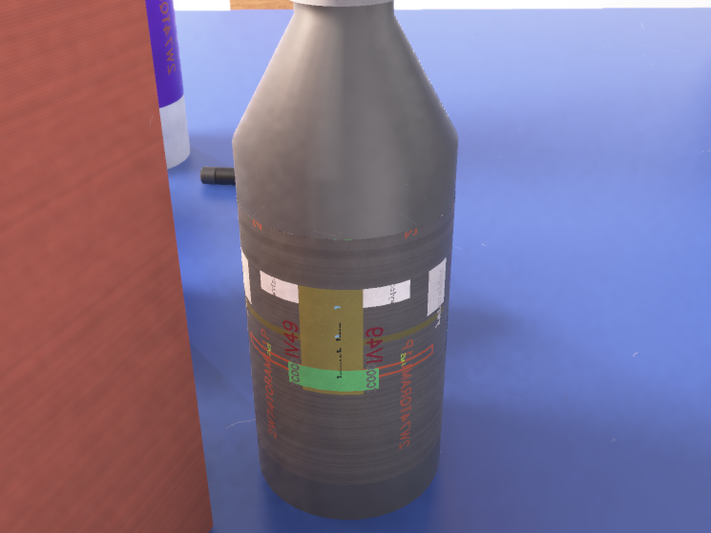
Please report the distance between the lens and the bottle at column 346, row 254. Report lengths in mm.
207
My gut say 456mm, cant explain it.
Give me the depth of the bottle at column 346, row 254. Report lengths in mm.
207
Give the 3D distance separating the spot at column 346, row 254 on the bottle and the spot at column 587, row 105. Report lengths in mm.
463
